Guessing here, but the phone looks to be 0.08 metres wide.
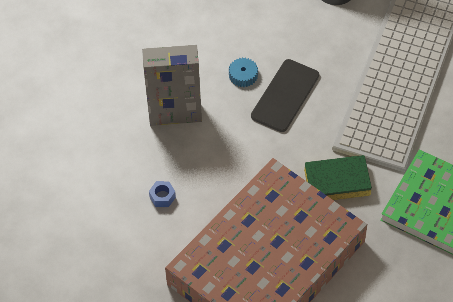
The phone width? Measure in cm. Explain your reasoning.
Depth ≈ 238.5 cm
Edge pixels: (268, 85), (301, 105)
Size in pixels = √((301 - 268)² + (105 - 85)²) = 39 px
Focal length ≈ 1350 px
True size = depth · size in pixels / focal length = 238.5 · 39 / 1350 = 6.9 cm
